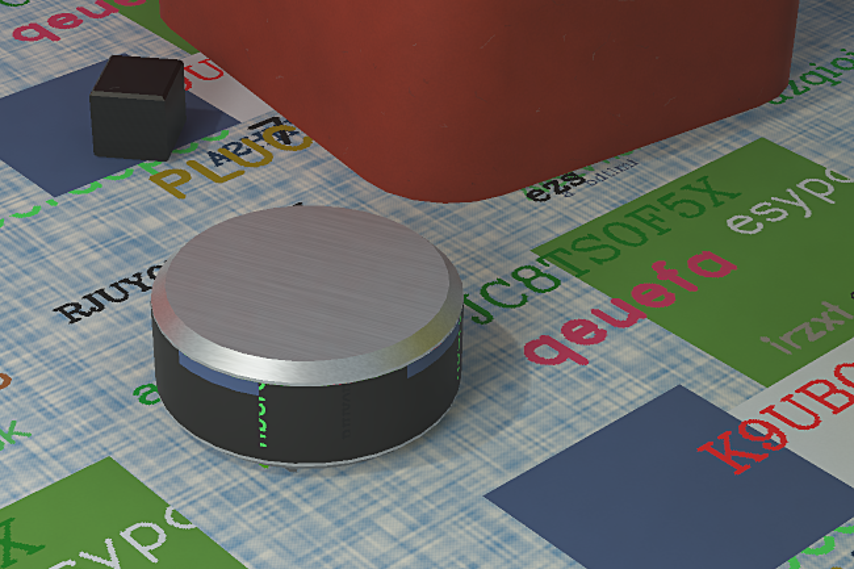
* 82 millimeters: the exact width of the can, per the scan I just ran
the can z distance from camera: 540 millimeters
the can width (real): 82 millimeters
